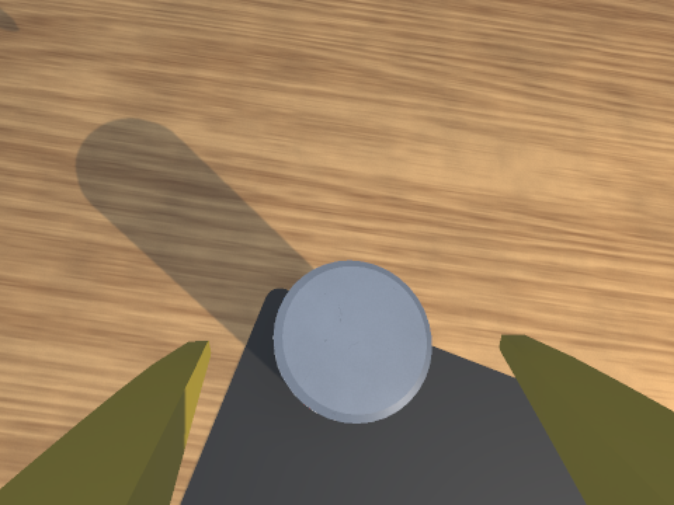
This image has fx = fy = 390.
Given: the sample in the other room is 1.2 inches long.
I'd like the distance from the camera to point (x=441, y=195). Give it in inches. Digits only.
13.1
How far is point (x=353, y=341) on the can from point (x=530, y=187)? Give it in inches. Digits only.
9.8
